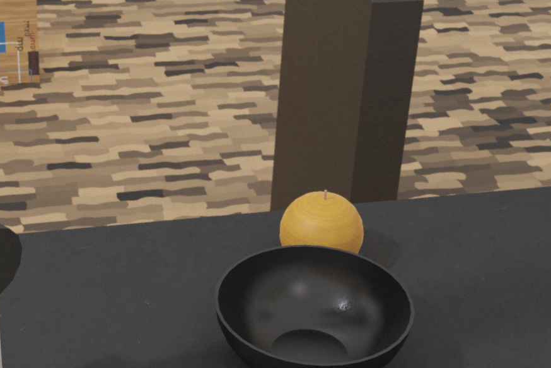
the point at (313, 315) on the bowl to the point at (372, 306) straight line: 57 mm
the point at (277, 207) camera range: 2498 mm
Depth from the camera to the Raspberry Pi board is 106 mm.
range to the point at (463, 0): 3768 mm
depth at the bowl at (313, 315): 1106 mm
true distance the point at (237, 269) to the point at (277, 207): 1422 mm
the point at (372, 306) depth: 1091 mm
